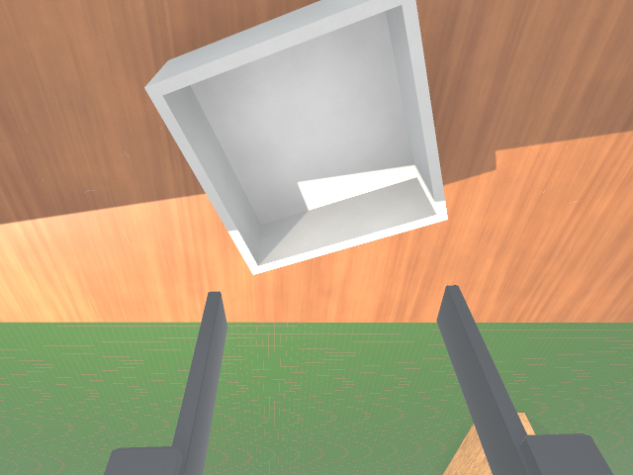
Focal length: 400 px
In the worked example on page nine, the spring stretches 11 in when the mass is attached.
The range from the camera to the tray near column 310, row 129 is 9.3 in.
